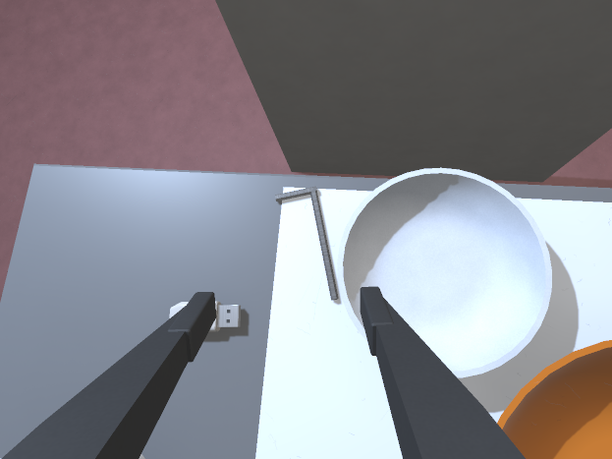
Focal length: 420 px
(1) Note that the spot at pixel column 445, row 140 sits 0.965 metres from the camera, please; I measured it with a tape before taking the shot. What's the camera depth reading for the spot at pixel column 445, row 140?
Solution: The spot at pixel column 445, row 140 sits 0.965 metres from the camera.
